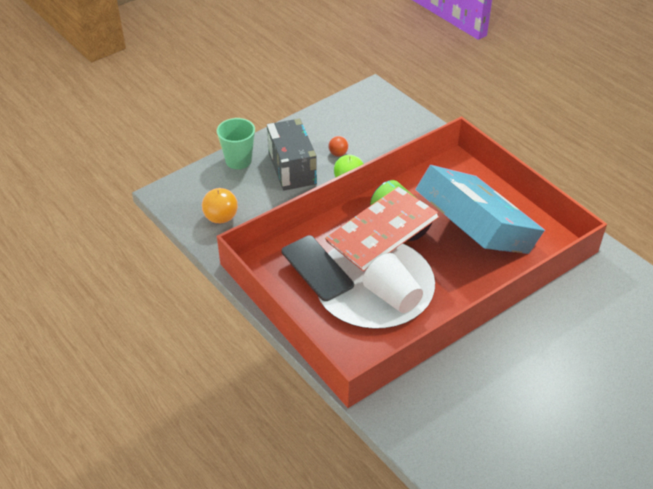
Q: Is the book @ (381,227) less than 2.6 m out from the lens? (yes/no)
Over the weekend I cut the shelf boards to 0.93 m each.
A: yes
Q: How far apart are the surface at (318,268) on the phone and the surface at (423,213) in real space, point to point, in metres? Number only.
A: 0.22
